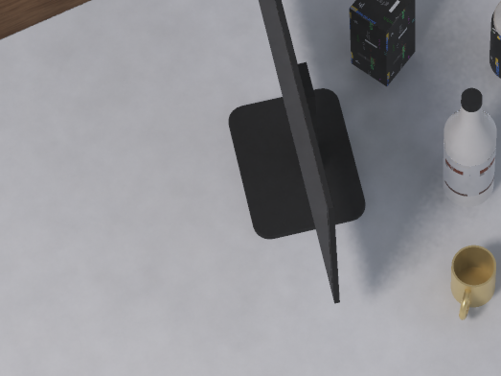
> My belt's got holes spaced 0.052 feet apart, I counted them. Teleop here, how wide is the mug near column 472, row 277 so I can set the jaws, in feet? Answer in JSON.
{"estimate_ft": 0.2}
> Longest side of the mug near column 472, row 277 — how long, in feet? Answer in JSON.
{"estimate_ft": 0.3}
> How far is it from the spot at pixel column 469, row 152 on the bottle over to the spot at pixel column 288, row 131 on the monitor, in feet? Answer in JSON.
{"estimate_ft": 1.1}
